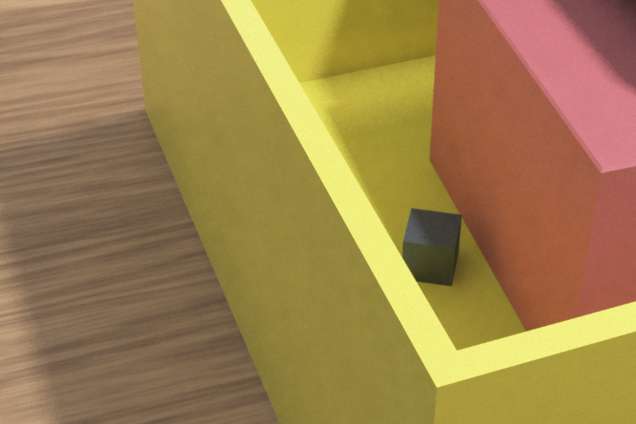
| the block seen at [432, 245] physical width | 17 mm |
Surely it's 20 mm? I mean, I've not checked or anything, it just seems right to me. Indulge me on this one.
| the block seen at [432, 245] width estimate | 17 mm |
